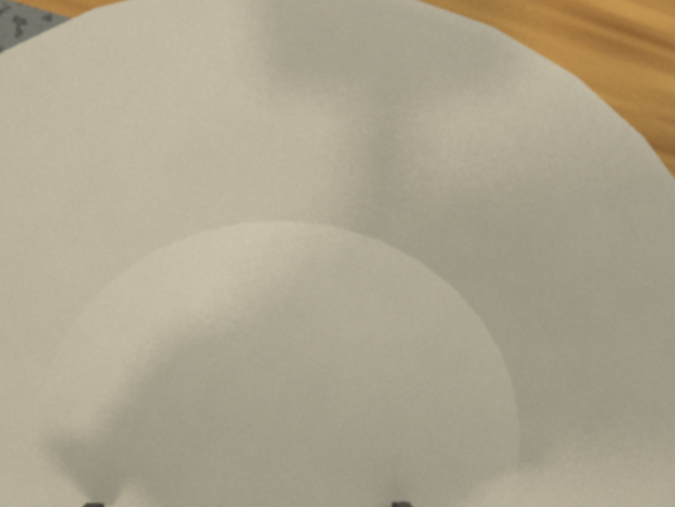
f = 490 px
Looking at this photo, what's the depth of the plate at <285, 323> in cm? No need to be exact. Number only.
14
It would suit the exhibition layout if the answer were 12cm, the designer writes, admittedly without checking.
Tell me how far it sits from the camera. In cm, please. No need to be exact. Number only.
14
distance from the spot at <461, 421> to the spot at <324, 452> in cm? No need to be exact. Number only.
4
